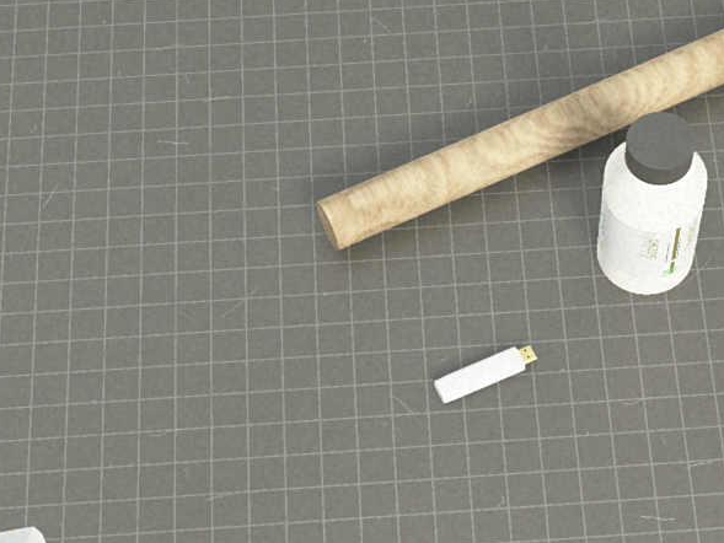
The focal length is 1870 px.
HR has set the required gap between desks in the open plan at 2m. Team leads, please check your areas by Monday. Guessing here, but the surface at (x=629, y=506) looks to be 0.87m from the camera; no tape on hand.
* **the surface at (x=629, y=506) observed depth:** 0.83m
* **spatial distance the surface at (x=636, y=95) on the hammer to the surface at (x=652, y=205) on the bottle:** 0.11m
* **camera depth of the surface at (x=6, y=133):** 0.95m
